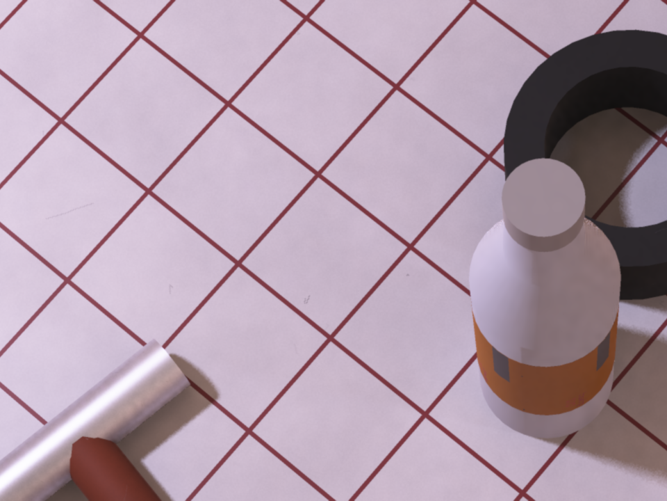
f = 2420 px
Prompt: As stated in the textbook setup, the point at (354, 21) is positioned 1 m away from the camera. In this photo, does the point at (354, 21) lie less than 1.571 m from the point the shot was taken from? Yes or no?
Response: yes

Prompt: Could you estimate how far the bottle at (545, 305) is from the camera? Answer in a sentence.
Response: That's 0.803 m.

